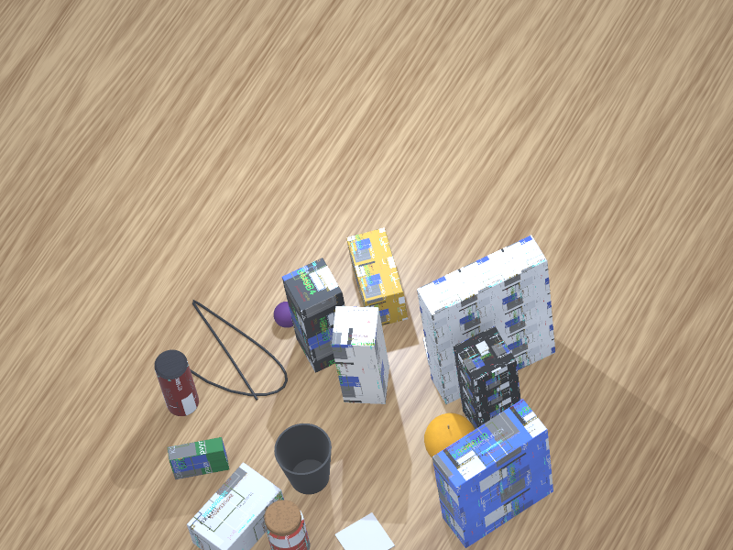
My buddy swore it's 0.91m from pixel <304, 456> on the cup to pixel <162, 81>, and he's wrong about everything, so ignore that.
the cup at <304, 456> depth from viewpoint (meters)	4.83
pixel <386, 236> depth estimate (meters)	4.93
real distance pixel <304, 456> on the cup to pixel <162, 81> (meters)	0.78
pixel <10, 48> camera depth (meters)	5.3
